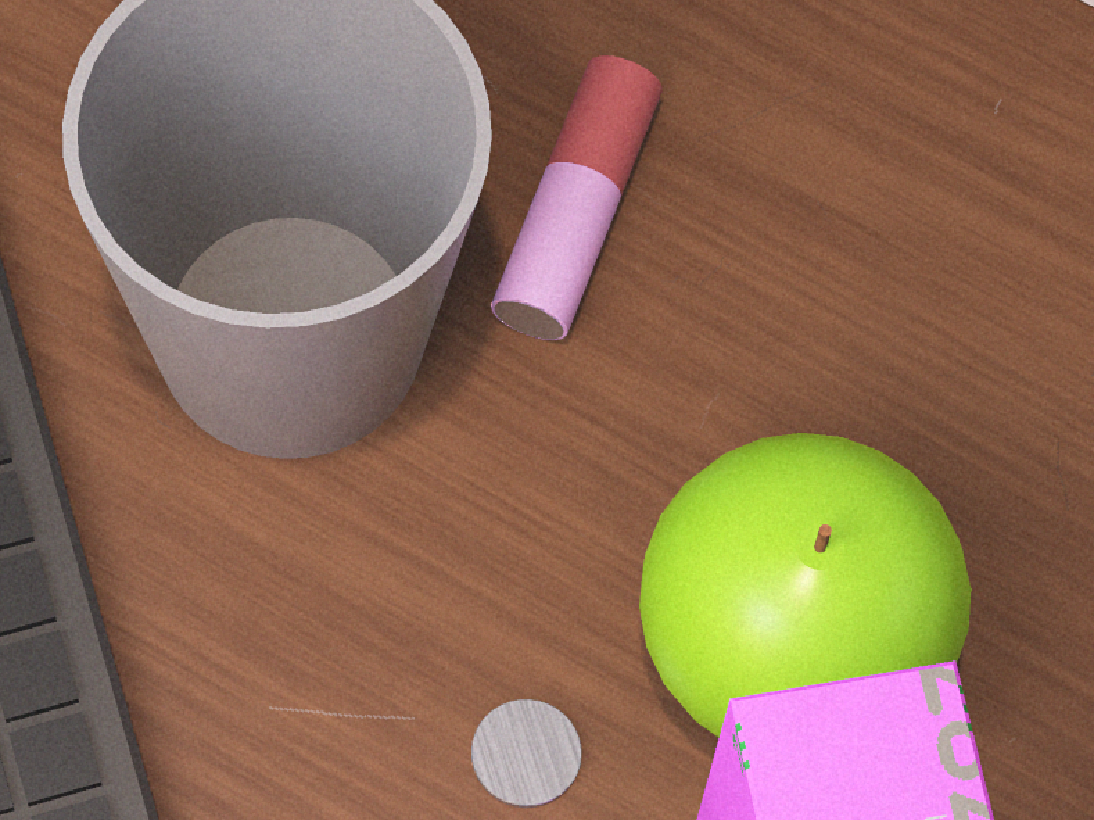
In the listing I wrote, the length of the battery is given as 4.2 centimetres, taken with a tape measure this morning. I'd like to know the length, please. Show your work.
Real span = 4.2 cm (as stated)
No estimate is needed, so the answer is 4.2 cm.
